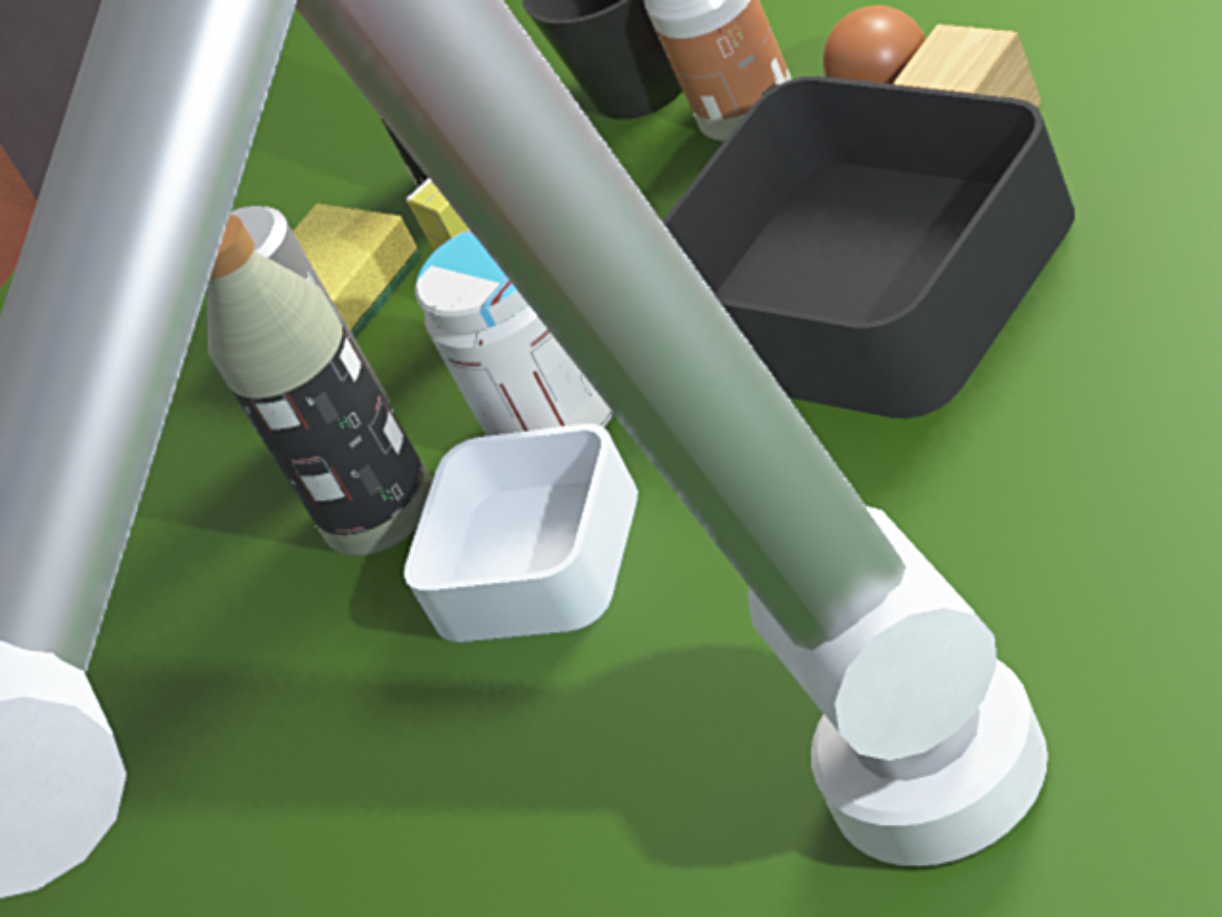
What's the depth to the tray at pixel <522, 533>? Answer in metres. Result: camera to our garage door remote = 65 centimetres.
1.44 m
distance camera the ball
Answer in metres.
1.53 m
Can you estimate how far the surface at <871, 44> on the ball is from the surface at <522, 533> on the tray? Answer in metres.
0.32 m
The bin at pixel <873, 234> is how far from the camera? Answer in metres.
1.5 m
